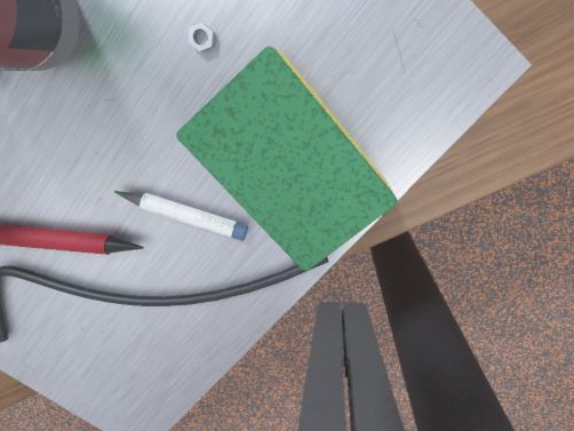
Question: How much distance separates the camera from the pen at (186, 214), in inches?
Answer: 9.7 in or so.

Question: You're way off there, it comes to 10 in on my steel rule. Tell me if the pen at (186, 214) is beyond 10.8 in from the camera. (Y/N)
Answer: N

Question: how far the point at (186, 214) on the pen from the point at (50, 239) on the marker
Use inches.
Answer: Straight line: 3.6 in.

